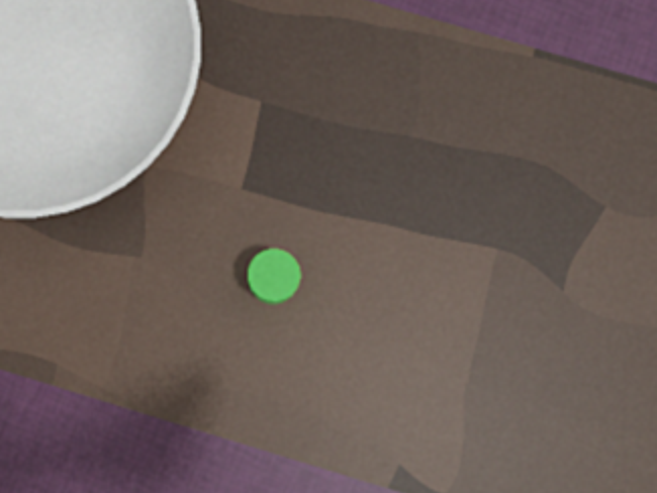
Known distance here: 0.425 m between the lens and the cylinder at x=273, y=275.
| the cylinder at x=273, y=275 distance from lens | 0.425 m |
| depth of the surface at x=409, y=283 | 0.46 m |
